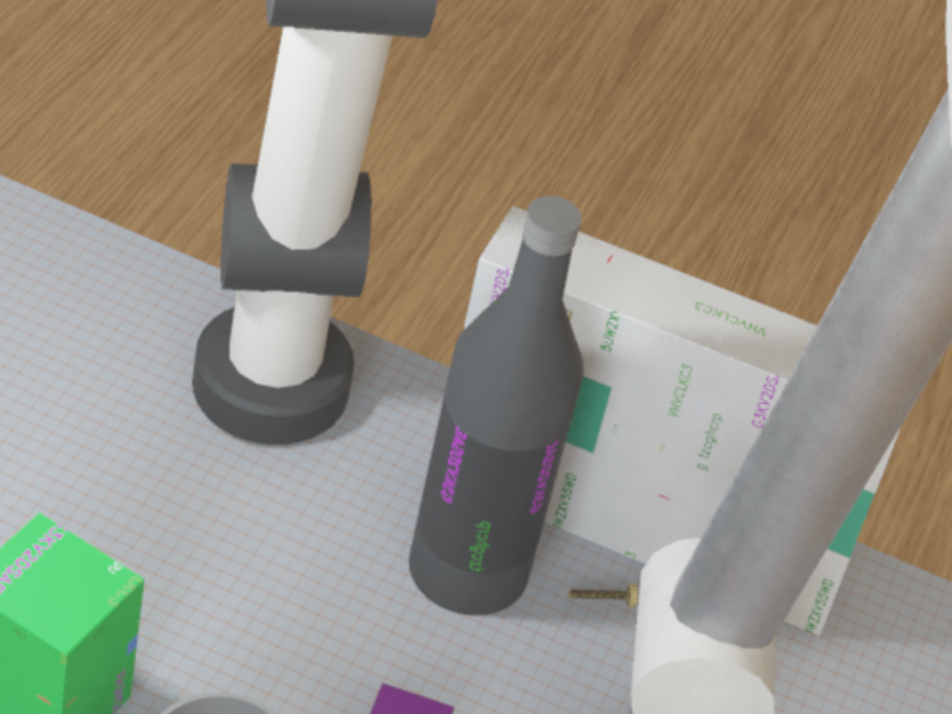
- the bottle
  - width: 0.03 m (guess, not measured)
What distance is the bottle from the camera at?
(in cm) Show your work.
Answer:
Physical span: about 7.4 cm
Opposite edges: (445, 389), (571, 421)
Span in pixels = sqrt((571 - 445)^2 + (421 - 389)^2) = 130 px
Focal length: about 2570 px
Distance from the camera = focal length * physical span / span in pixels = 2570 * 7.4 / 130 = 146.3 cm
